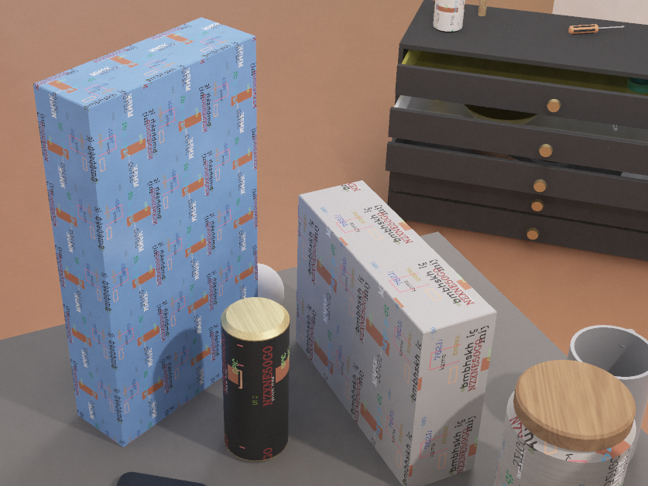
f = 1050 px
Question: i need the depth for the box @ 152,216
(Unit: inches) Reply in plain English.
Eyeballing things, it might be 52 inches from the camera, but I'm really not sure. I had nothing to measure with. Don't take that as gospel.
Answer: Its depth is about 30.9 inches.

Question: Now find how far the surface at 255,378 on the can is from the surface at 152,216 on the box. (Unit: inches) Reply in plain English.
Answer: Estimated: 5.8 inches.

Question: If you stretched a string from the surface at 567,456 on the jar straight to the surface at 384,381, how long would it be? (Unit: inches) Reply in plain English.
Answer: About 6.5 inches, straight-line.

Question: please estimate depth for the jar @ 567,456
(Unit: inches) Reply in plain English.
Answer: Depth: 28.2 inches.

